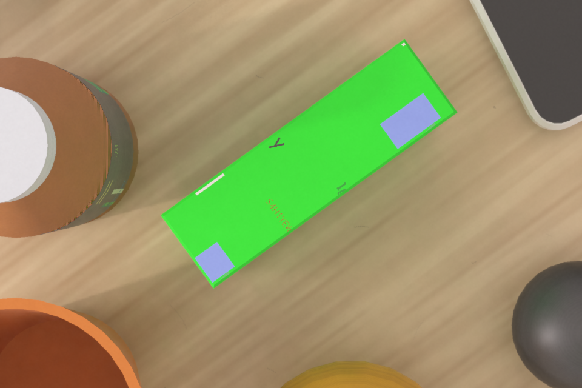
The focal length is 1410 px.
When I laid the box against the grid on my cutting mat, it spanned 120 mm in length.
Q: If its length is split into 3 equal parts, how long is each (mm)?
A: 40 mm
